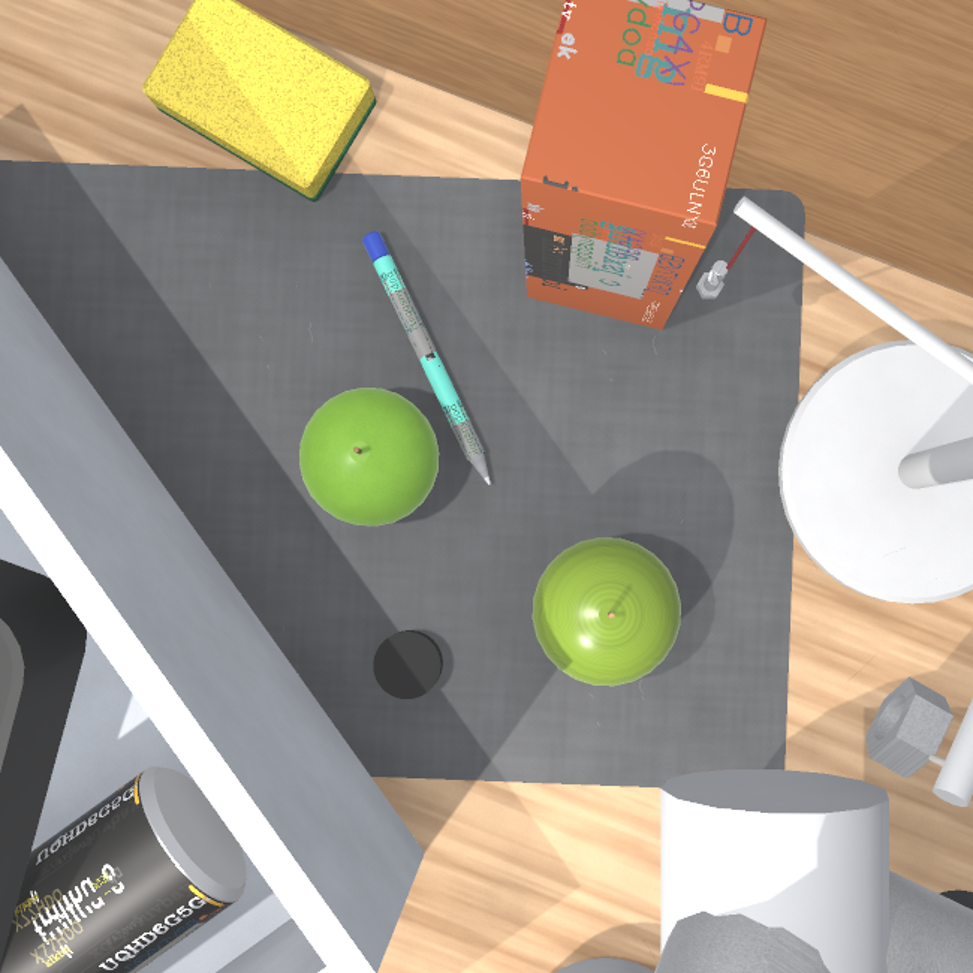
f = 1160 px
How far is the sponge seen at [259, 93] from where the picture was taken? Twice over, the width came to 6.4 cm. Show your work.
Real size: about 6.4 cm (given)
Endpoints: (226, 150), (294, 36)
Size in pixels = sqrt((294 - 226)^2 + (150 - 36)^2) = 133 px
Distance from the camera = focal length * real size / size in pixels = 1160 * 6.4 / 133 = 55.8 cm
